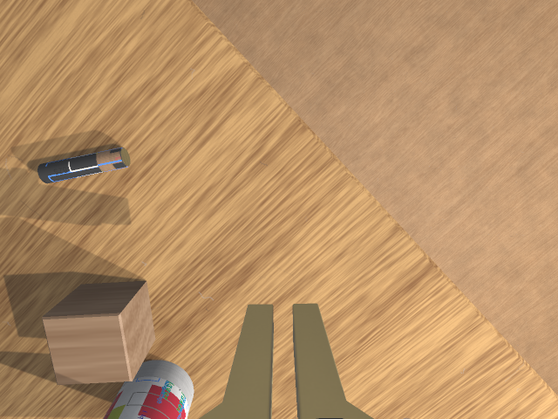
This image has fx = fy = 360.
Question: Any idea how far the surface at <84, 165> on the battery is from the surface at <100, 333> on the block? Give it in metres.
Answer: It comes to 0.083 meters.

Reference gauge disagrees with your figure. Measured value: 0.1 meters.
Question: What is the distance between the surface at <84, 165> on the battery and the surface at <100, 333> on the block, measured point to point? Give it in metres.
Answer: No need to estimate: it's 0.1 meters.

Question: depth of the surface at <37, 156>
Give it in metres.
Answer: The depth is 0.232 meters.

